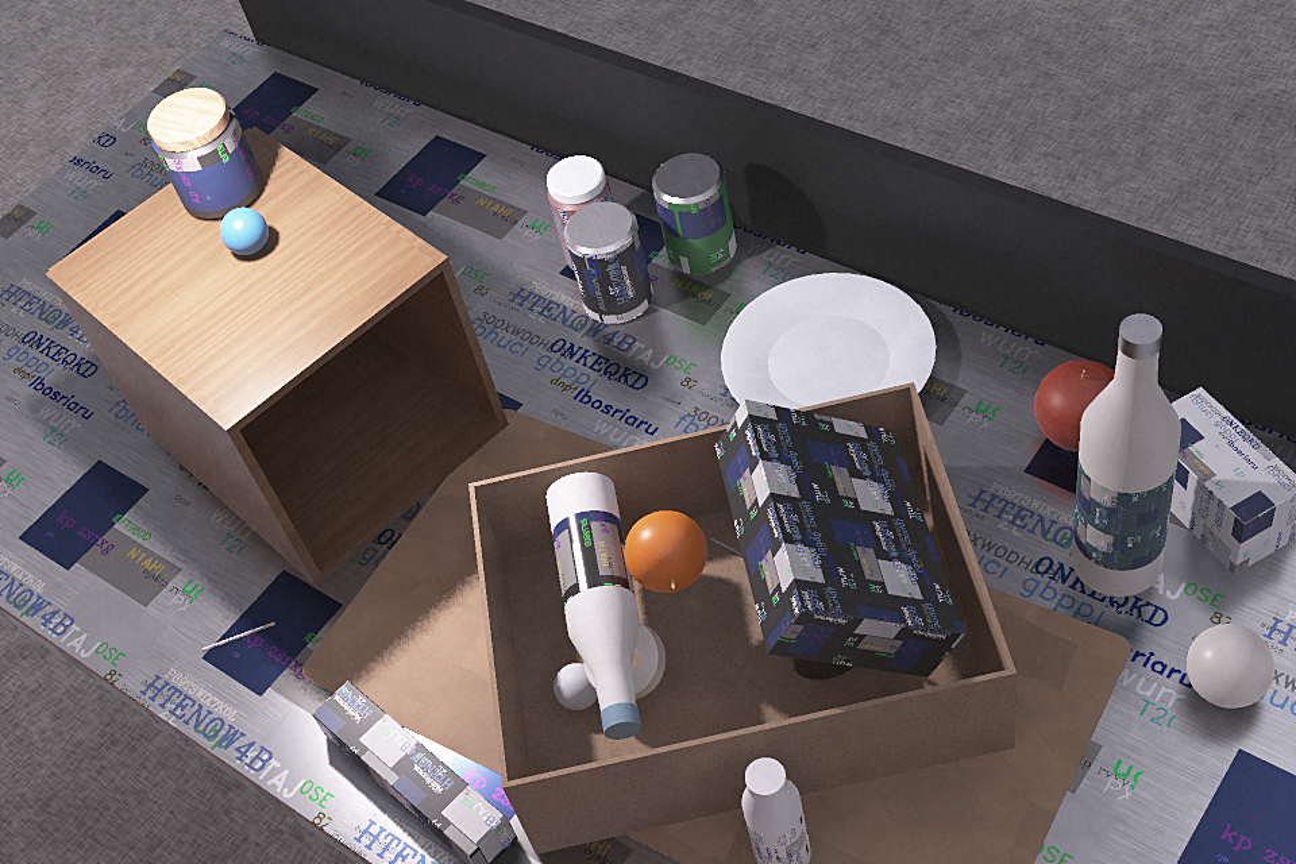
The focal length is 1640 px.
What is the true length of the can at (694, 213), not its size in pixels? Approx. 0.12 metres
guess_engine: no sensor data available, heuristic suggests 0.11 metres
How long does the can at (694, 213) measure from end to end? Approx. 0.12 metres
